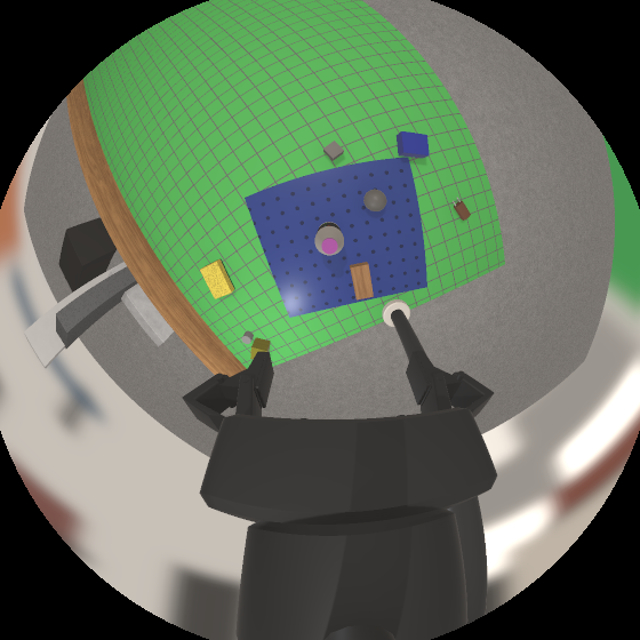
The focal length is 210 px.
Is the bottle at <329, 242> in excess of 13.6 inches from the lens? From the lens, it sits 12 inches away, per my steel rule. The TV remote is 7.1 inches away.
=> Nope.
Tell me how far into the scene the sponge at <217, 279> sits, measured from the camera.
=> ~18.4 inches.
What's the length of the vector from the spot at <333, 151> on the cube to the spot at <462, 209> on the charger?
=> ~12.2 inches.
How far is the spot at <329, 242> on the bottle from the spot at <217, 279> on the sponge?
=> ~12.2 inches.
